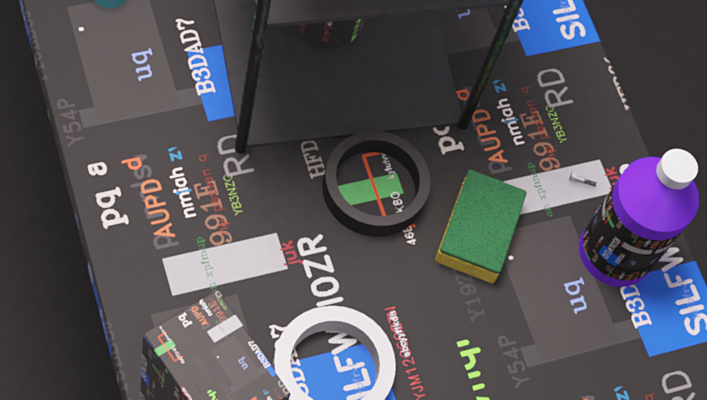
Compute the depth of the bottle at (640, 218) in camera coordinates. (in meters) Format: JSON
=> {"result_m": 1.234}
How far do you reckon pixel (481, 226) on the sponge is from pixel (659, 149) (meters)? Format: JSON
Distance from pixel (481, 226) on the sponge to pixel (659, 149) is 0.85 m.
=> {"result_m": 0.85}
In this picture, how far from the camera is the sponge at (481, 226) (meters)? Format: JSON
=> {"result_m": 1.213}
